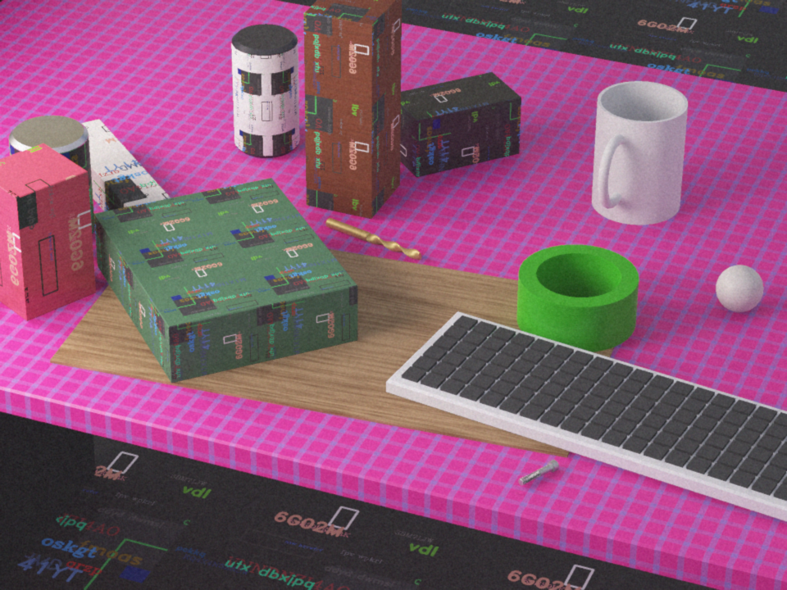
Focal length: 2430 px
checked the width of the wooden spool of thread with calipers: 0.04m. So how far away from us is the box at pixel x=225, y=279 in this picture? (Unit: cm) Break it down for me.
Physical size ≈ 19.7 cm
Edges: (120, 301), (331, 253)
Size in the image = √((331 - 120)² + (301 - 253)²) = 216 px
Depth = focal length · physical size / size in the image = 2430 · 19.7 / 216 = 221.6 cm
